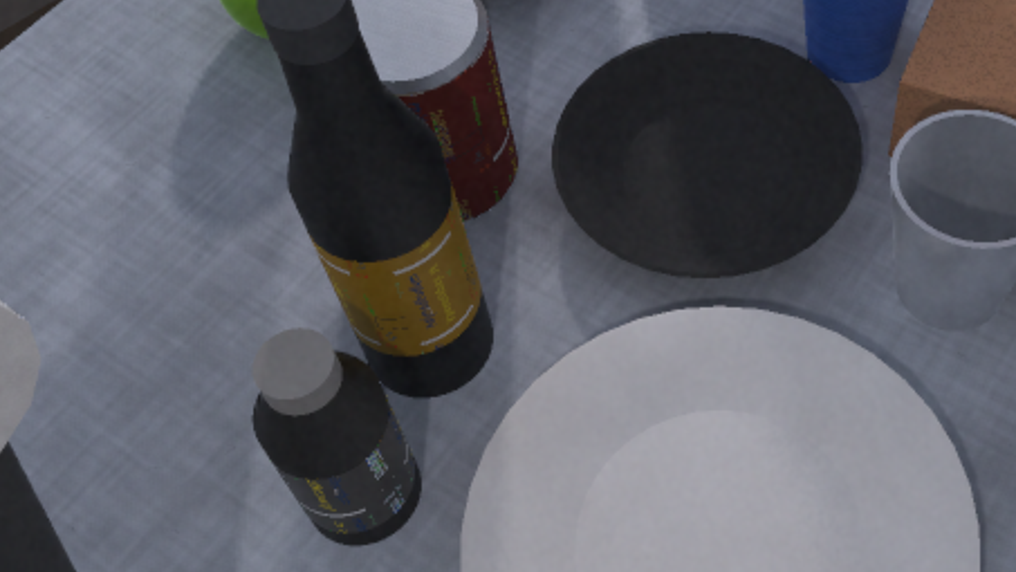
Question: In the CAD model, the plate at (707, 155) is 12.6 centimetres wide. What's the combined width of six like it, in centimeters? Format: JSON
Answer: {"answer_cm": 75.6}

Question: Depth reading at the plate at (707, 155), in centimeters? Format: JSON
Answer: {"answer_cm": 56.8}

